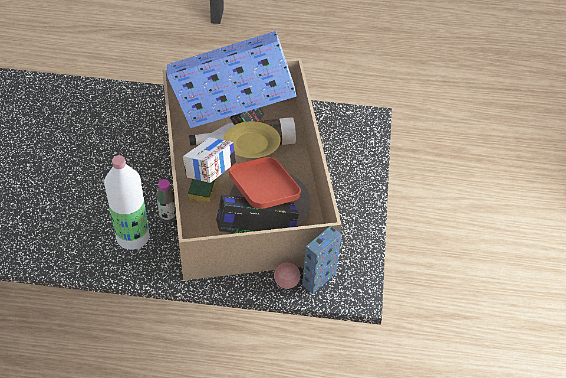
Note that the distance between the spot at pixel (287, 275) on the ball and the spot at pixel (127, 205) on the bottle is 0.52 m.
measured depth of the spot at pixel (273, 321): 3.44 m
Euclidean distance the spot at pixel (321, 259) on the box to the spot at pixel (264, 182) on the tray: 0.36 m
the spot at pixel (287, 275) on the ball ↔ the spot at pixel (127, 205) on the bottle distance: 0.52 m
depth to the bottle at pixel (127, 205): 2.49 m
